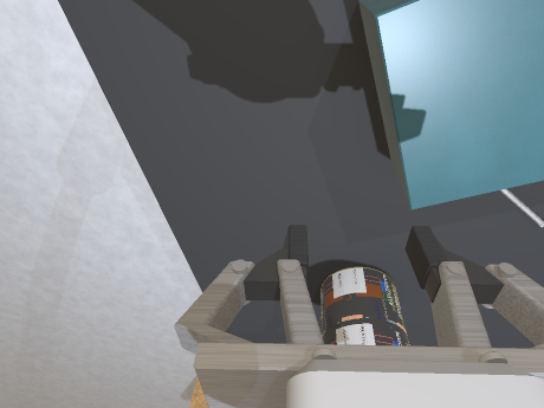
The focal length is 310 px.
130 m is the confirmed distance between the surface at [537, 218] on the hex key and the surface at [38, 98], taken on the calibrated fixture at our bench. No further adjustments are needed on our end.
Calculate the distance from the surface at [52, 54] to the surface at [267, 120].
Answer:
Approximately 103.6 cm.
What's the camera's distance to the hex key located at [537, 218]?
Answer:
Approximately 24.2 cm.
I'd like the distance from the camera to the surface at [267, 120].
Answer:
It's about 21.9 cm away.
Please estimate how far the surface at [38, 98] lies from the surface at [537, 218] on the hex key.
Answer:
I think there's been a mix-up: it looks like 129.2 cm, not 130 m.
